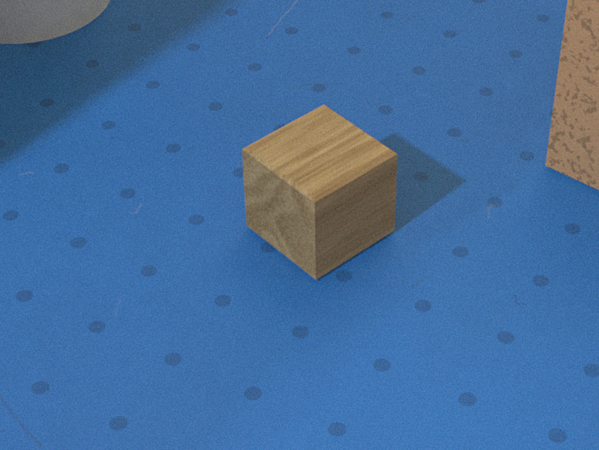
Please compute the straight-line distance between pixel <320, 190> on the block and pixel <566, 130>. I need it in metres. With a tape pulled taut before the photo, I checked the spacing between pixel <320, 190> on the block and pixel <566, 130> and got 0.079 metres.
0.079 metres.
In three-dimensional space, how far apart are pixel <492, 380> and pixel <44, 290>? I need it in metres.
Around 0.117 metres.
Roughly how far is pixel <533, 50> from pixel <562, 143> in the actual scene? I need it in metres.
Around 0.062 metres.
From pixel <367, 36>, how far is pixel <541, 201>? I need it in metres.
Around 0.093 metres.
